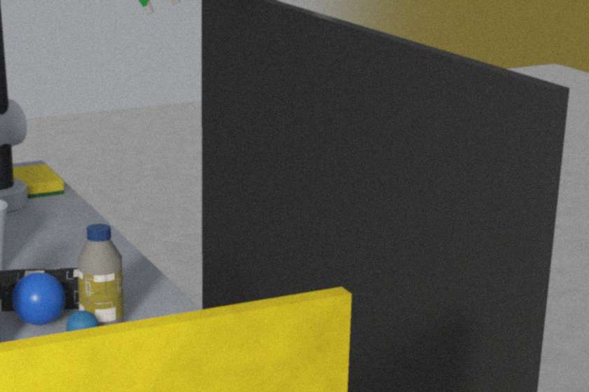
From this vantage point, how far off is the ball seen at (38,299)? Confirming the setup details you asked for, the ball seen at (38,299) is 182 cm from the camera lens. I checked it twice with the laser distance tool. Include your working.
Depth = 182.0 cm (given)
Answer: 182.0 cm
